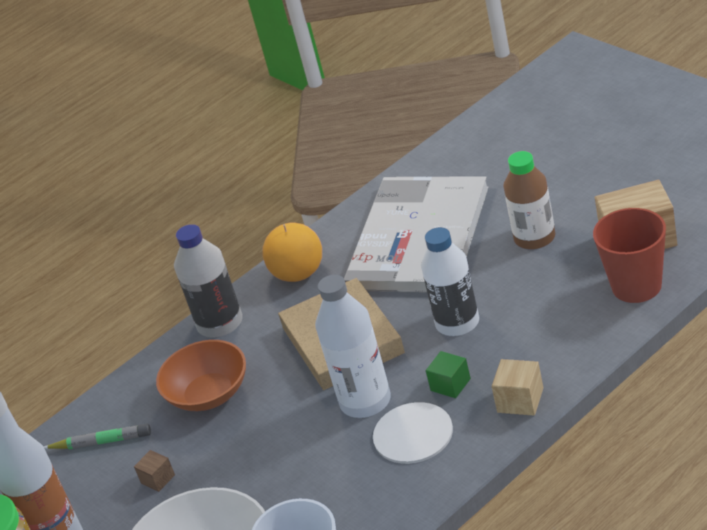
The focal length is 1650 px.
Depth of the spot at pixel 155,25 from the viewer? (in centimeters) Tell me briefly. The camera is 457 cm from the spot at pixel 155,25.
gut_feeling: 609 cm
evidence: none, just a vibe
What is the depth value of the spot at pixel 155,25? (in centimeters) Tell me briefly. 457 cm or so.
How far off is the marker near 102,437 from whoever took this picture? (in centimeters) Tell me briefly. Depth: 194 cm.
